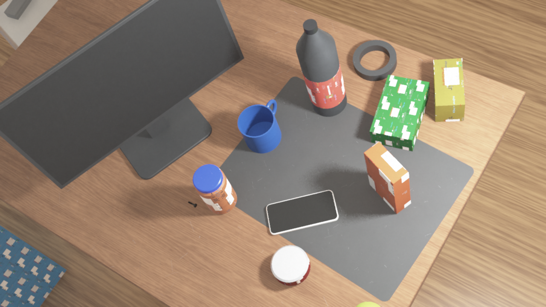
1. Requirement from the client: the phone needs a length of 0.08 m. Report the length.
0.16 m
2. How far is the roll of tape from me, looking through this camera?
1.75 m
